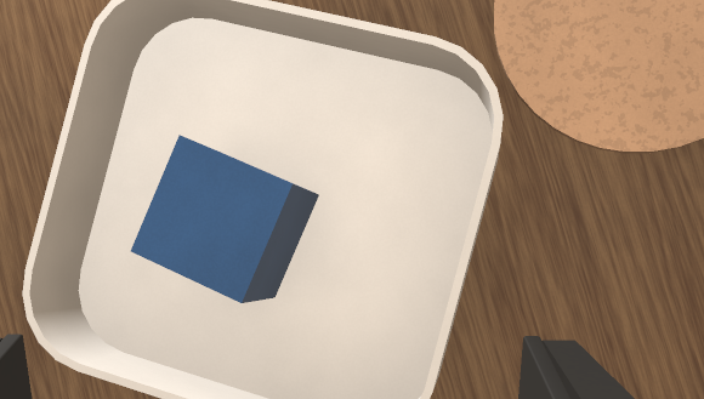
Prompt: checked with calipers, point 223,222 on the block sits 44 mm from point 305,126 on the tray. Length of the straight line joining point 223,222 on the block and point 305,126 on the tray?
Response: 44 mm

